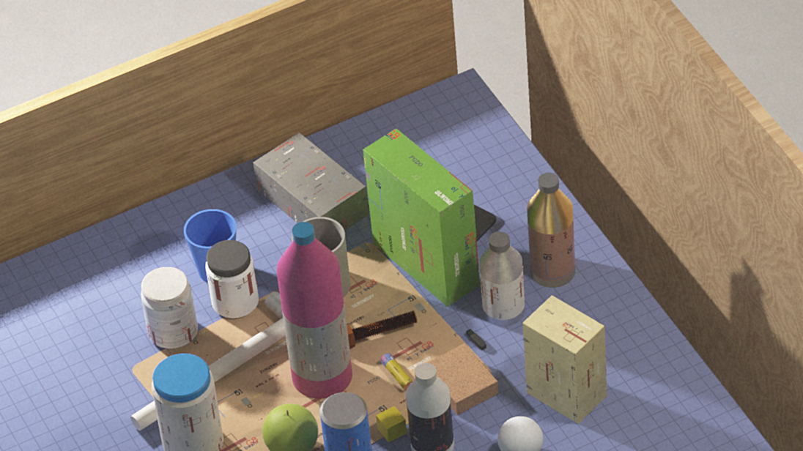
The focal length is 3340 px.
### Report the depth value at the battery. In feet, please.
15.8

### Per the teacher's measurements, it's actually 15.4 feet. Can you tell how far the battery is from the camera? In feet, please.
15.4

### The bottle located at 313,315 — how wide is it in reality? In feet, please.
0.3

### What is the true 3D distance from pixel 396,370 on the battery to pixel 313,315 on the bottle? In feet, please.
0.6

